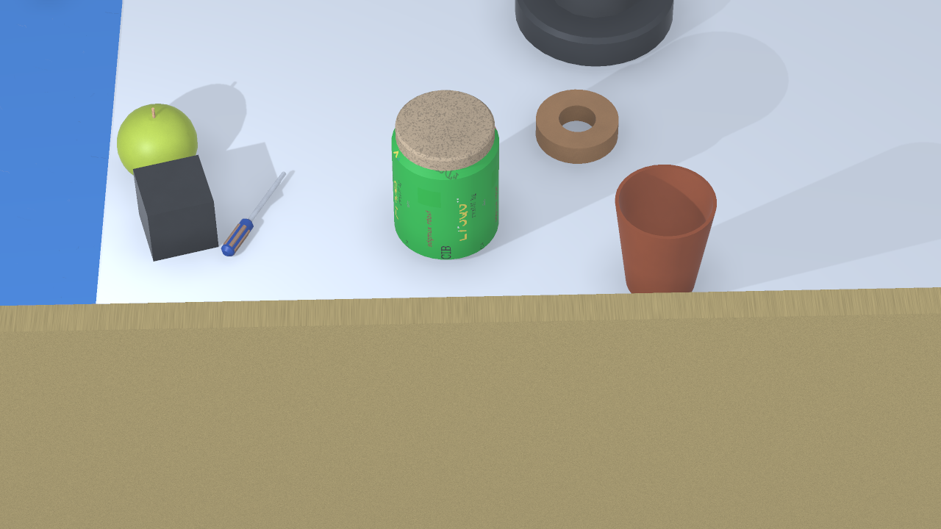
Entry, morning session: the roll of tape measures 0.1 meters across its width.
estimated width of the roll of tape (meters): 0.1
